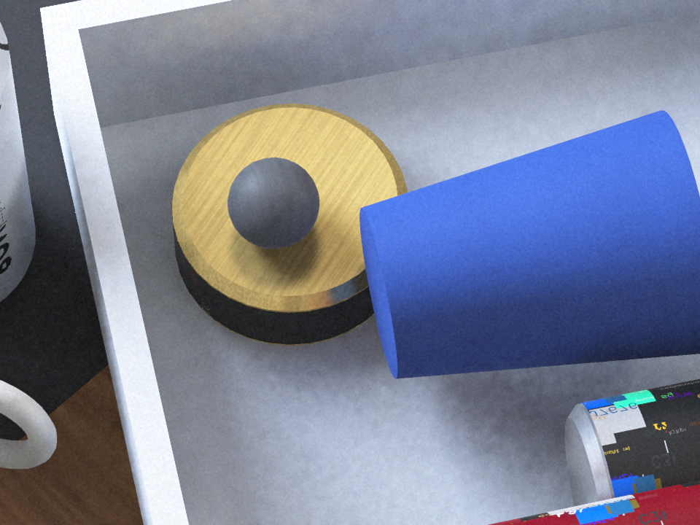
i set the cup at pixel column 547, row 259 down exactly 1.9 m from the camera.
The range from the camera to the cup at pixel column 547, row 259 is 1.9 m.
